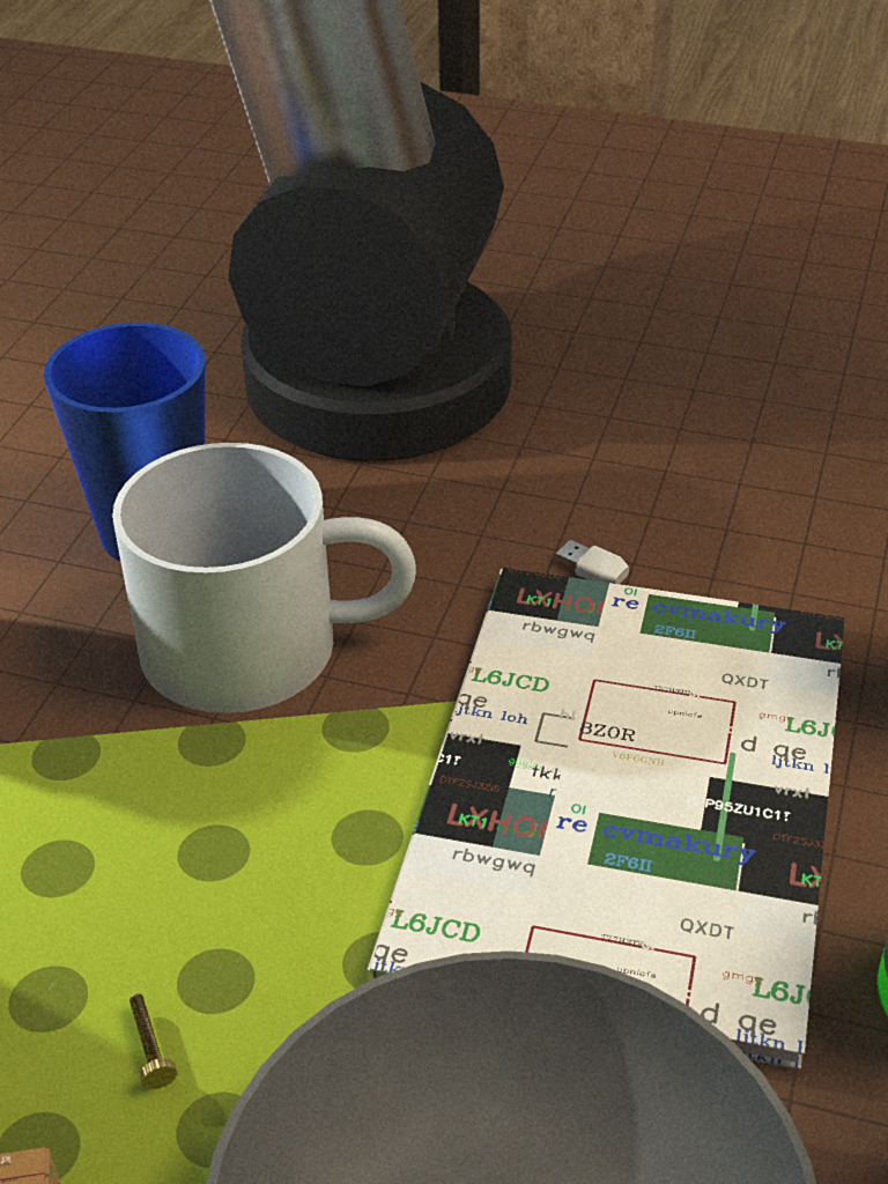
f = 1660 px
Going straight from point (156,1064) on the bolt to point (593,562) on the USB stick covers 30.3 cm.
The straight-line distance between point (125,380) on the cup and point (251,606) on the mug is 15.9 cm.
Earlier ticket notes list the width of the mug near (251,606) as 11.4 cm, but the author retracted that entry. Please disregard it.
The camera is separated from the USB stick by 73.9 cm.
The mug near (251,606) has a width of 11.5 cm.
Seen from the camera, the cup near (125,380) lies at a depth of 75 cm.
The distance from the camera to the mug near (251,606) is 64.9 cm.
